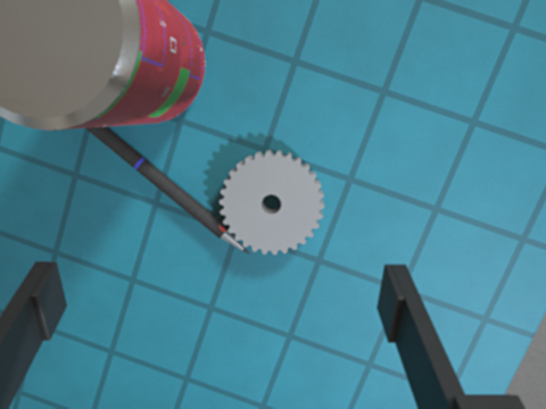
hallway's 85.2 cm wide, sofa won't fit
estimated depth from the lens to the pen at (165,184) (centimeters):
27.4
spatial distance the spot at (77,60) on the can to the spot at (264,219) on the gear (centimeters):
14.2
